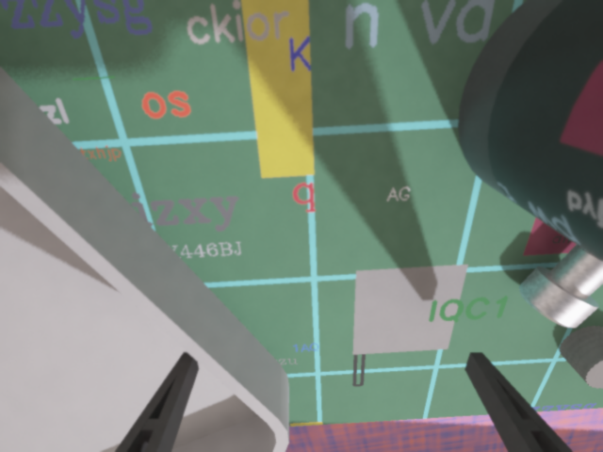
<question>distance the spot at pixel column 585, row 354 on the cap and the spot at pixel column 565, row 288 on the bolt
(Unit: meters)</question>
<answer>Around 0.043 metres.</answer>
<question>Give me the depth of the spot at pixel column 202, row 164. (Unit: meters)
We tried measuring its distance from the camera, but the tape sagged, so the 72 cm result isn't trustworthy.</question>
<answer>Around 0.089 metres.</answer>
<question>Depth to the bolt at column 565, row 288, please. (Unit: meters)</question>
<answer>Around 0.098 metres.</answer>
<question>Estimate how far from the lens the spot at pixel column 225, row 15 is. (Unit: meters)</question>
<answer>Around 0.073 metres.</answer>
